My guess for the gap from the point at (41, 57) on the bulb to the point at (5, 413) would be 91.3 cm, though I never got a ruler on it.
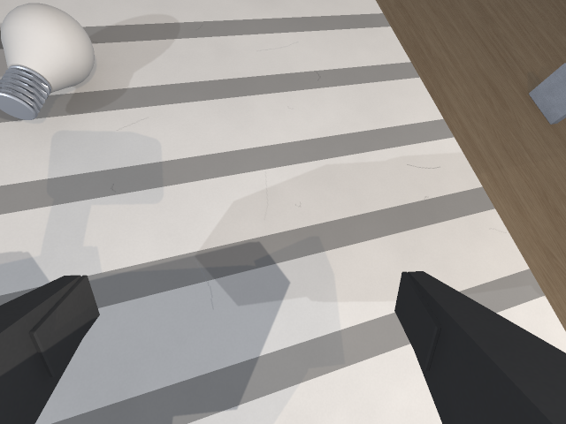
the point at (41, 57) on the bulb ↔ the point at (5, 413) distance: 13.9 cm.
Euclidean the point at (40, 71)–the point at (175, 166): 6.9 cm.
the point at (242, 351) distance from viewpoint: 12.8 cm.
